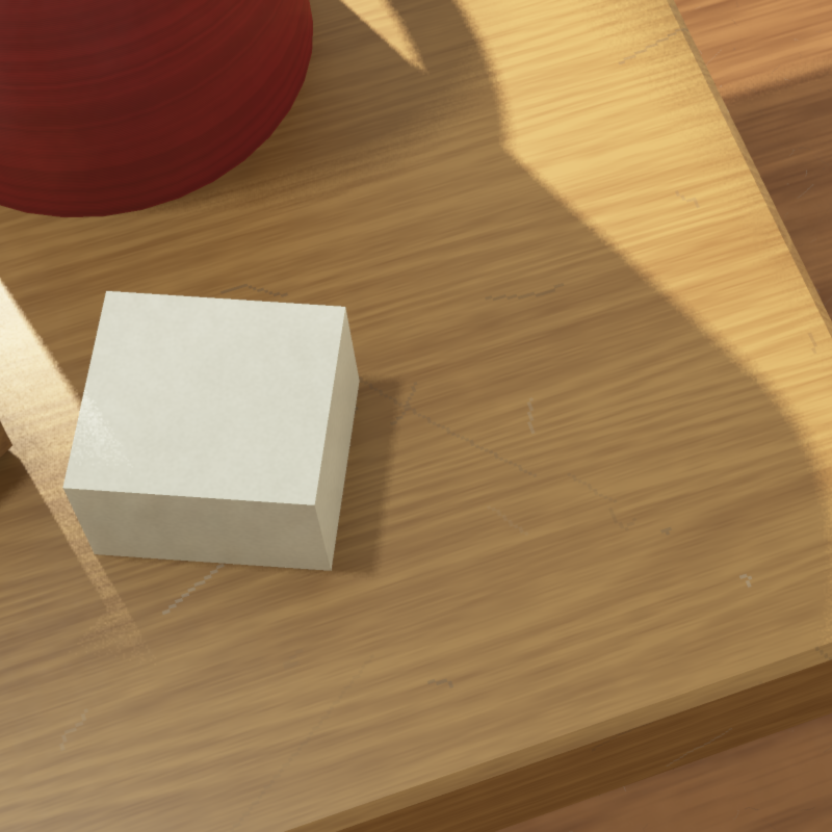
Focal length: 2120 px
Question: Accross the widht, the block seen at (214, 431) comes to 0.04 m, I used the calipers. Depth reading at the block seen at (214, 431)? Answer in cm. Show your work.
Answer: Real size = 4.0 cm (from the question)
Edge pixels: (78, 420), (349, 439)
Apparent size = sqrt((349 - 78)^2 + (439 - 420)^2) = 272 px
Distance from the camera = focal length * real size / apparent size = 2120 * 4.0 / 272 = 31.2 cm
